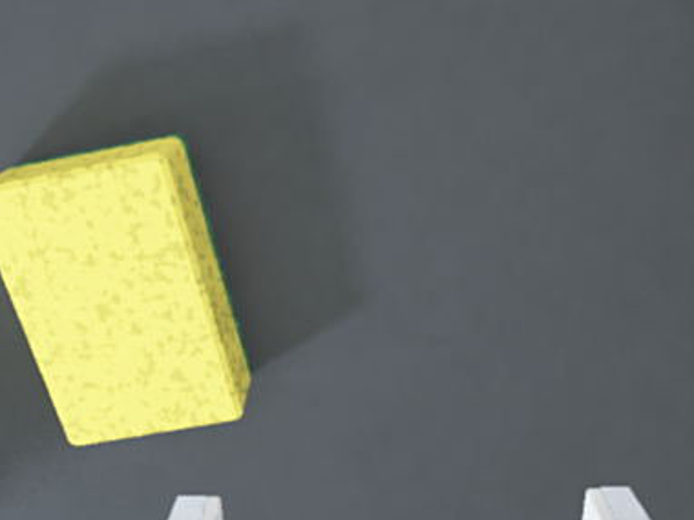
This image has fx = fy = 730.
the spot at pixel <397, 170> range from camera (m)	0.281
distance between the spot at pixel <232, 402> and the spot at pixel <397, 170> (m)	0.109
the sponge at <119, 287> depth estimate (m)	0.264
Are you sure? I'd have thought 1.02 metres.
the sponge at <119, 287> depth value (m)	0.264
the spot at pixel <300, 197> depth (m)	0.285
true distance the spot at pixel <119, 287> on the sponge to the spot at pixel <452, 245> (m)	0.127
